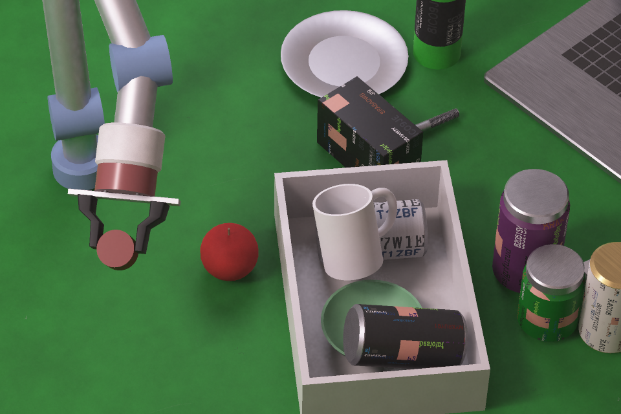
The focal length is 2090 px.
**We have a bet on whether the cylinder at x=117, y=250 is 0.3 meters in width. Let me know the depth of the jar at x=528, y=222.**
about 2.28 meters

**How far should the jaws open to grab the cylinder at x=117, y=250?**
about 0.04 meters

